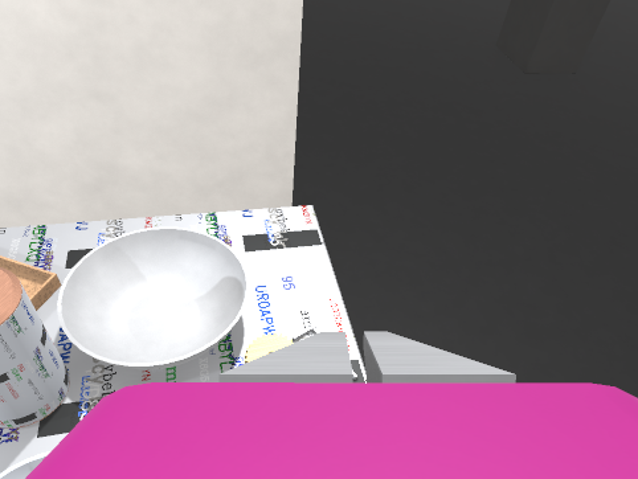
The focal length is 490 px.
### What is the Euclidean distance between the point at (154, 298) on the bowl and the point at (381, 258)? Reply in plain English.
I get 124.9 centimeters.

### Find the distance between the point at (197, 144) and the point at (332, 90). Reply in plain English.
Close to 191.2 centimeters.

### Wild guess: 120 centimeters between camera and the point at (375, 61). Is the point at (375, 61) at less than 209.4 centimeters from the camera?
nope

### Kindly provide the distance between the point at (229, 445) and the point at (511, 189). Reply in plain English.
Close to 213.8 centimeters.

